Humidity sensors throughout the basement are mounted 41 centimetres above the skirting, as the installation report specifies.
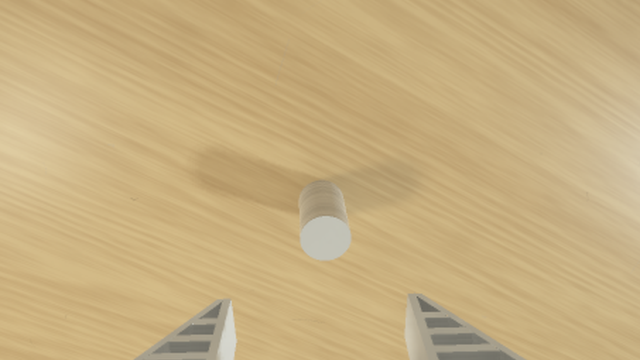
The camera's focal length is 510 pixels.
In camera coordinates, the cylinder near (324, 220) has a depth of 25 centimetres.
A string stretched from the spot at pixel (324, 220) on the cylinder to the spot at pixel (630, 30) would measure 18 centimetres.
